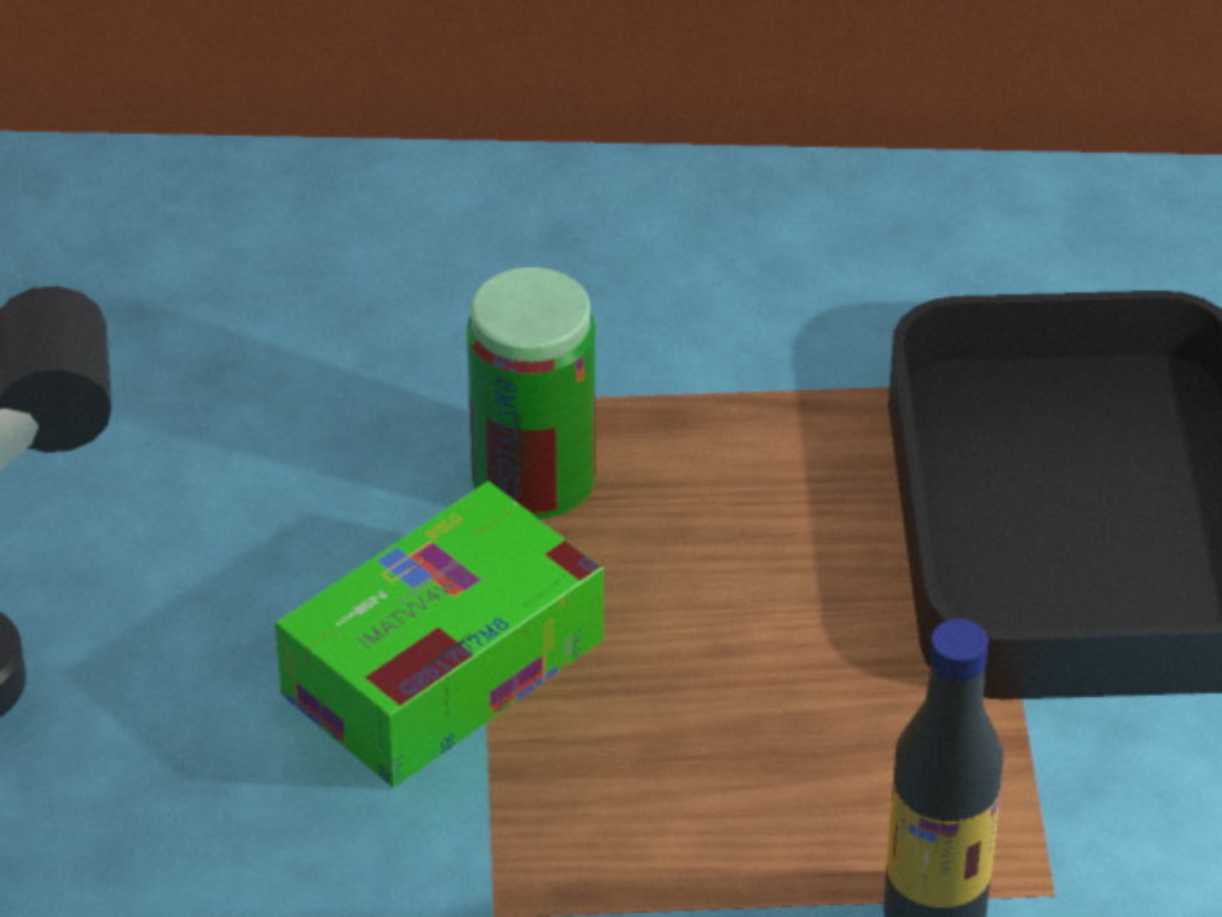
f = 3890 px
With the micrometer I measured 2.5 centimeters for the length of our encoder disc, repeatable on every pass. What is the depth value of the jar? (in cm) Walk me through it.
Real span ≈ 15.8 cm
Opposite edges: (530, 268), (530, 511)
Apparent span = 511 - 268 = 243 px
Distance from the camera = focal length · real span / apparent span = 3890 · 15.8 / 243 = 252.9 cm
